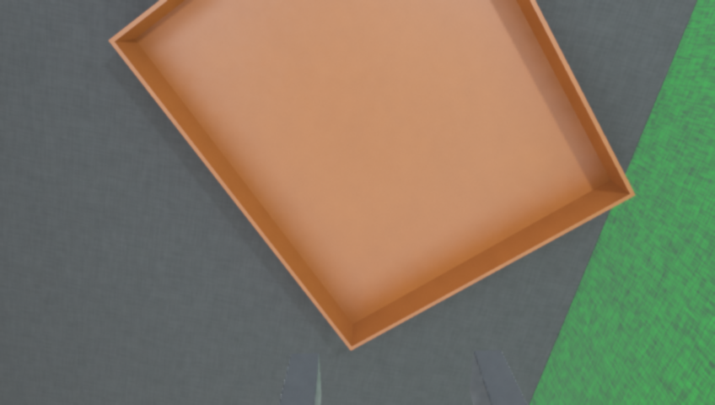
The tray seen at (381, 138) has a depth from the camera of 396 mm.
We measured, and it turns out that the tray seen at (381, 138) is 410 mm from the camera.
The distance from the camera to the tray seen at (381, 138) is 410 mm.
